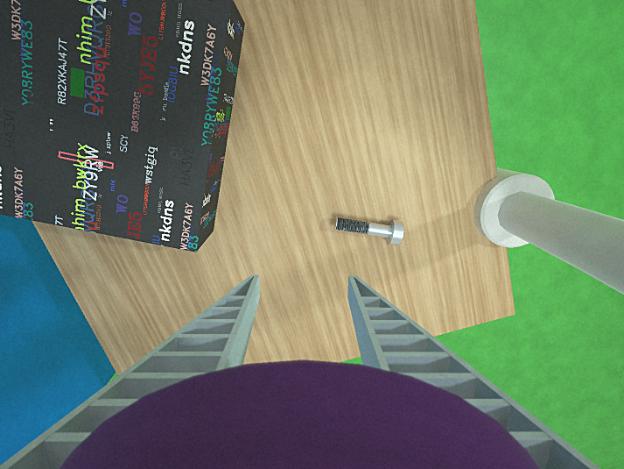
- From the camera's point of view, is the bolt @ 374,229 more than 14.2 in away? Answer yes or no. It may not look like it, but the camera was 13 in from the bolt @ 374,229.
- No
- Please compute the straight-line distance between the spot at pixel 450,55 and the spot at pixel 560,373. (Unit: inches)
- 49.7 in
